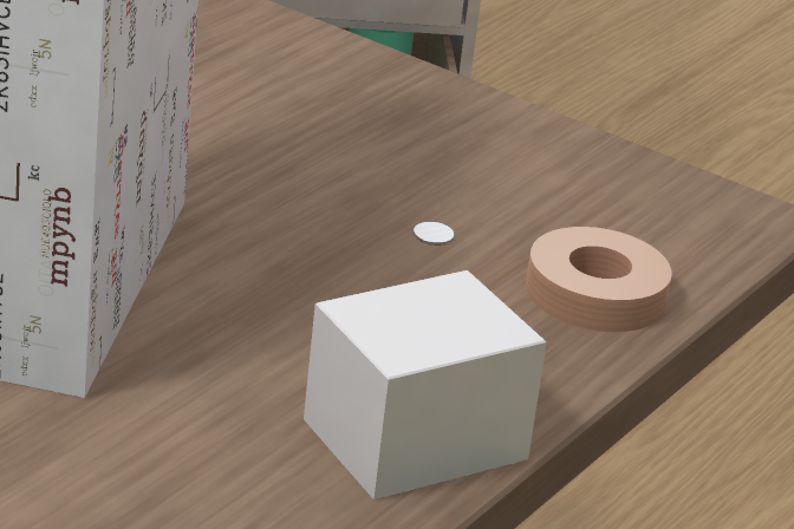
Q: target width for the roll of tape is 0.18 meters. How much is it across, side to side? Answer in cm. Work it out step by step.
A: Depth ≈ 106.7 cm
Edges: (529, 267), (667, 291)
Span in pixels = √((667 - 529)² + (291 - 267)²) = 140 px
Focal length ≈ 2110 px
Real span = depth × span in pixels / focal length = 106.7 × 140 / 2110 = 7.1 cm
